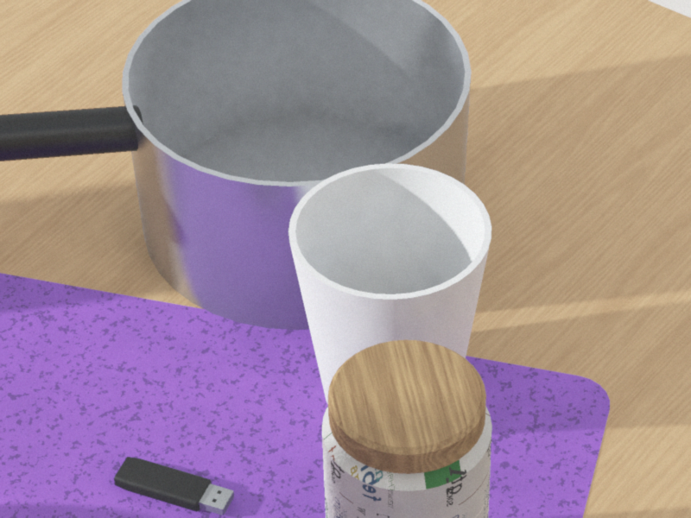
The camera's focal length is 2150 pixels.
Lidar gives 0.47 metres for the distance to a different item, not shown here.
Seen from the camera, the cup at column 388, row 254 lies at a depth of 1.009 metres.
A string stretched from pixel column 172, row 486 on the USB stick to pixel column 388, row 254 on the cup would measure 0.149 metres.
